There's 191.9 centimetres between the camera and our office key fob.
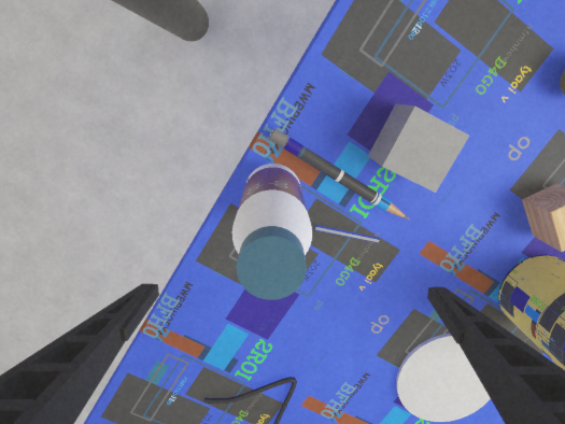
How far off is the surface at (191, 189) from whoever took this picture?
106.9 centimetres.

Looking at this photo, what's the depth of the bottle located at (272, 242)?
16.3 centimetres.

